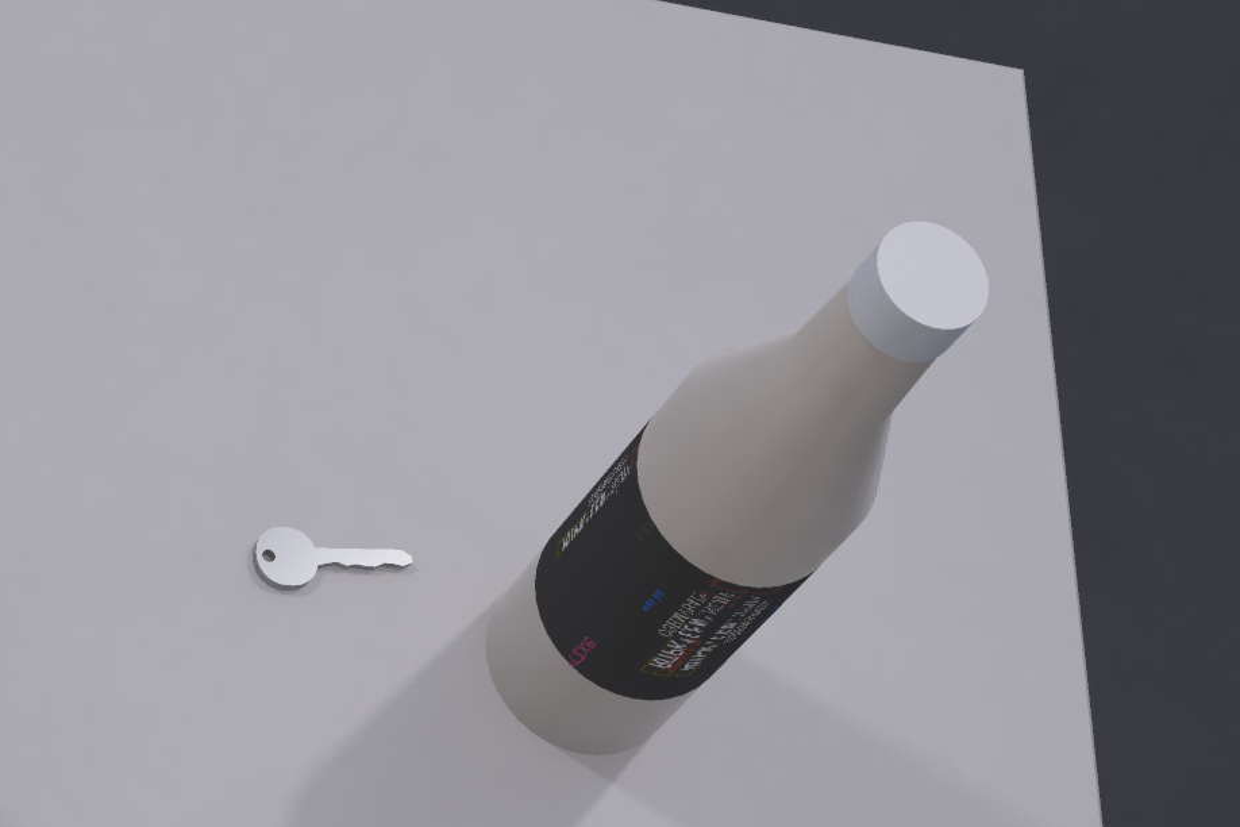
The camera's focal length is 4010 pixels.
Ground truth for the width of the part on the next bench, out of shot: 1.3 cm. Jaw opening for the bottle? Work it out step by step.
Depth ≈ 104.8 cm
Opposite edges: (663, 404), (824, 560)
Span in pixels = √((824 - 663)² + (560 - 404)²) = 224 px
Real span = depth · span in pixels / focal length = 104.8 · 224 / 4010 = 5.9 cm
